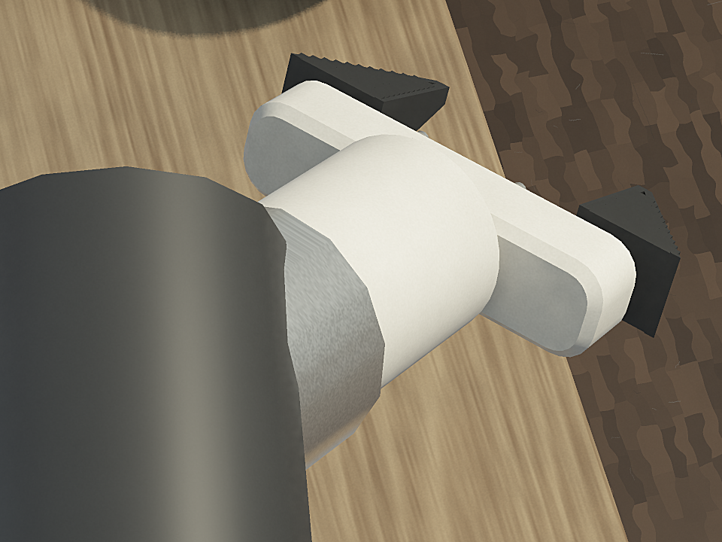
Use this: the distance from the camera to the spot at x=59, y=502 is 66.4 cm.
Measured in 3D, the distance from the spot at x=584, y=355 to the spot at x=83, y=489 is 114.5 cm.
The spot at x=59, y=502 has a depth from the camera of 66.4 cm.
